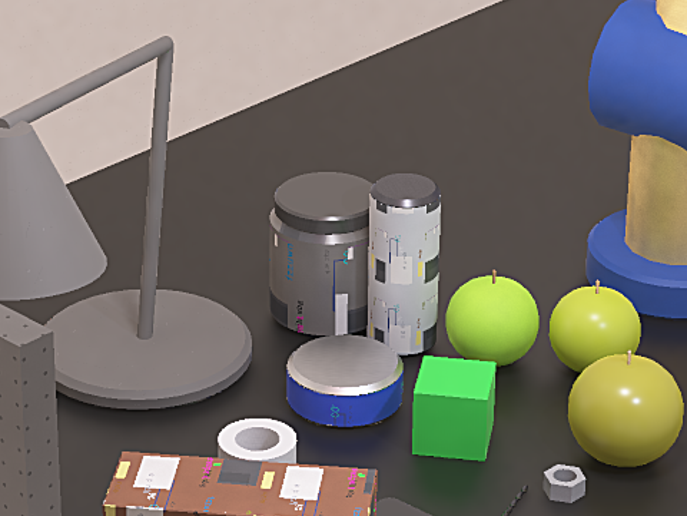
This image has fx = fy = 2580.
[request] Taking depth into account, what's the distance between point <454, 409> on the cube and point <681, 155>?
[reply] Approx. 0.31 m.
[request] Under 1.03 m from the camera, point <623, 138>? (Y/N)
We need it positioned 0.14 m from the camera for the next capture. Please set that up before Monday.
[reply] N.
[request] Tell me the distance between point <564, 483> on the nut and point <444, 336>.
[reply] Approx. 0.24 m.
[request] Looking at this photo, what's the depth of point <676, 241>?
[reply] Approx. 2.02 m.
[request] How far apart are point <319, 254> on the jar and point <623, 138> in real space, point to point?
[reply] Approx. 0.47 m.
